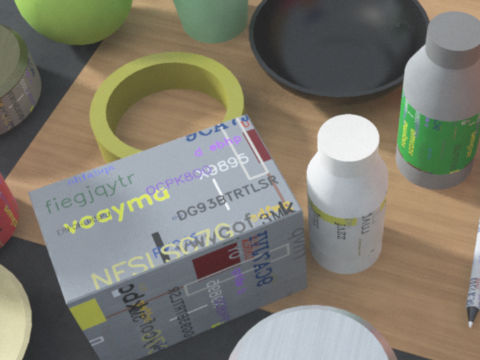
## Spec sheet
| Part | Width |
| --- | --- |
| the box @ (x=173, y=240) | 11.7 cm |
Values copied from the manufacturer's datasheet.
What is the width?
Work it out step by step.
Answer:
Actual span = 11.7 cm, as given
So the width is 11.7 cm.
